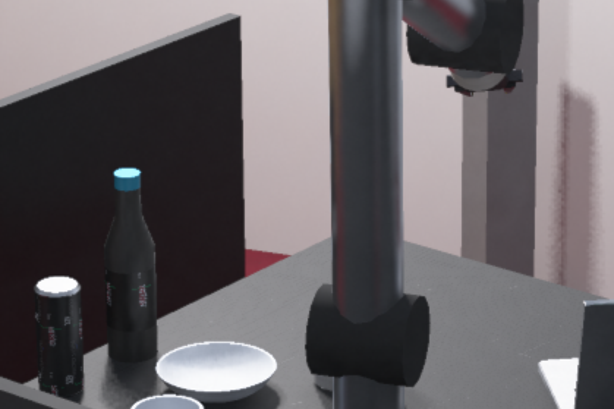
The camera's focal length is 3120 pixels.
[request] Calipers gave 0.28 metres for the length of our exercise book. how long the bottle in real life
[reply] 0.24 metres
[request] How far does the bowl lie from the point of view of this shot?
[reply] 3.69 metres
